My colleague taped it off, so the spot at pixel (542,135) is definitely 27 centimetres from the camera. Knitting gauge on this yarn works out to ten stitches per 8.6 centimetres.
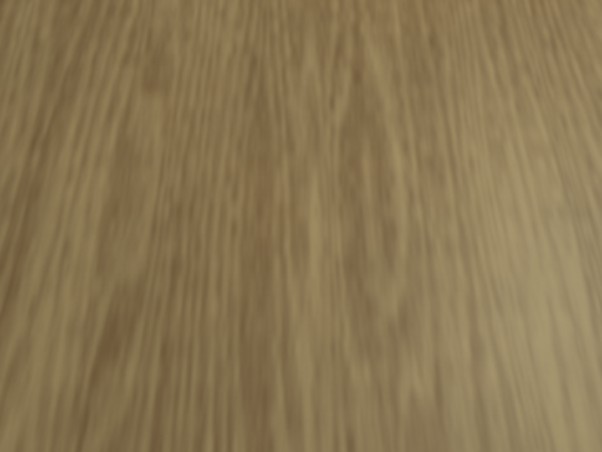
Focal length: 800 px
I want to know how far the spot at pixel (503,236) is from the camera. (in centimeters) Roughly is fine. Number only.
24
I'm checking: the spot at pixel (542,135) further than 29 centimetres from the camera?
nope
